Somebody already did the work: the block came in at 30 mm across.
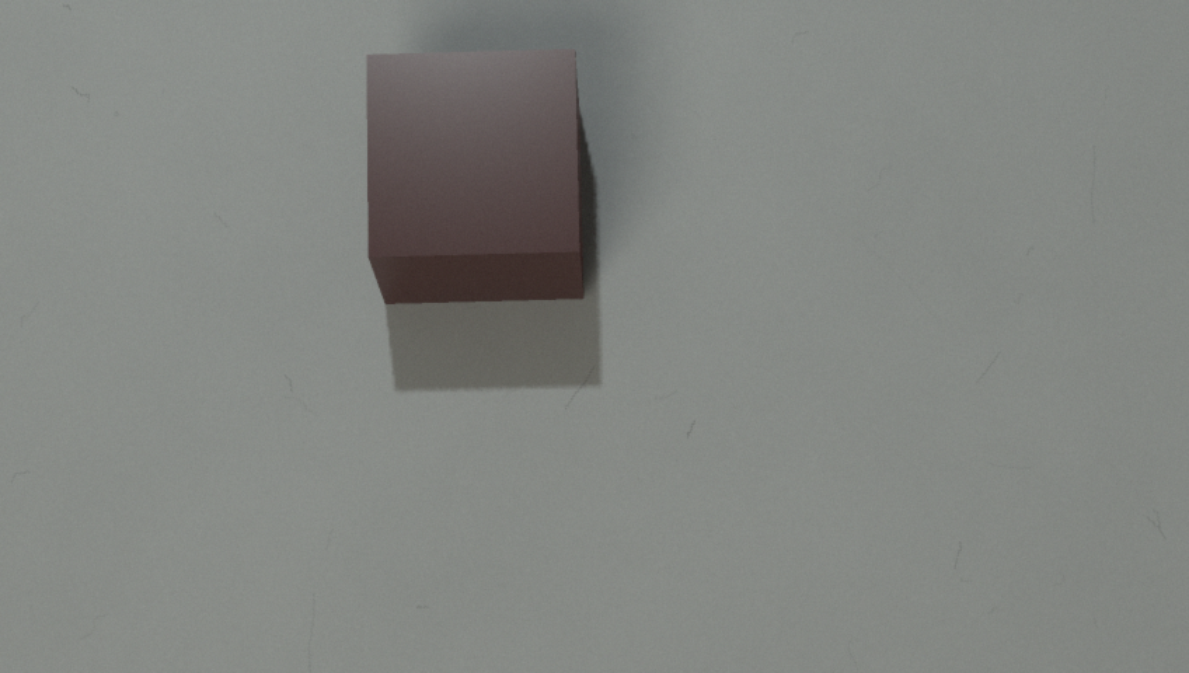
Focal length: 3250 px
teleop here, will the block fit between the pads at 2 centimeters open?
no
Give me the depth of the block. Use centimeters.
approx. 46.1 centimeters
